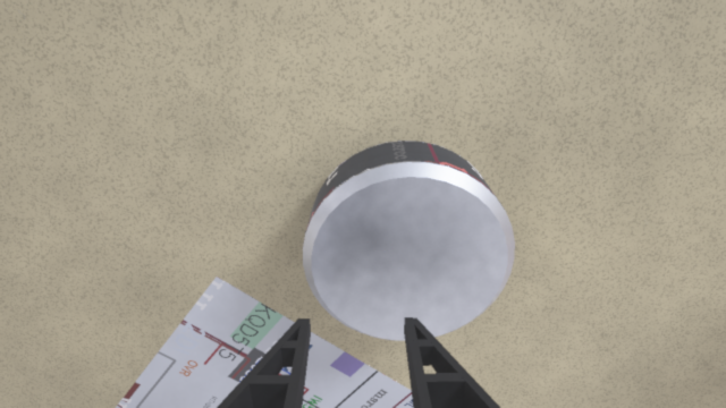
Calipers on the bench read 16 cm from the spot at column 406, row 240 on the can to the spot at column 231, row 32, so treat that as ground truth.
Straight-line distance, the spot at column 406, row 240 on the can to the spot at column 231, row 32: 16 cm.
